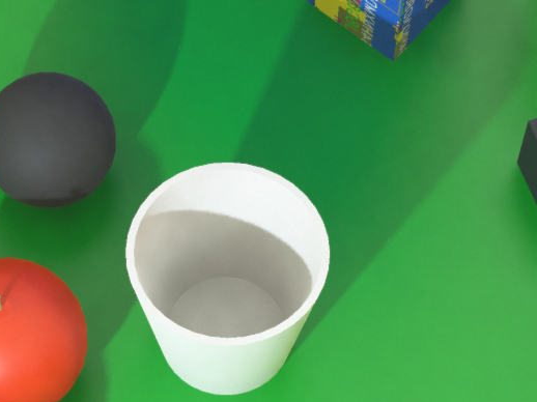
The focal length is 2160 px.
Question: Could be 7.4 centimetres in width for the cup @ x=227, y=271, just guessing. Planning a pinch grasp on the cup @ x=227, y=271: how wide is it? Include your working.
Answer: Depth ≈ 81.8 cm
Opposite edges: (130, 227), (306, 316)
Span in the image = √((306 - 130)² + (316 - 227)²) = 197 px
Physical span = depth × span in the image / focal length = 81.8 × 197 / 2160 = 7.5 cm
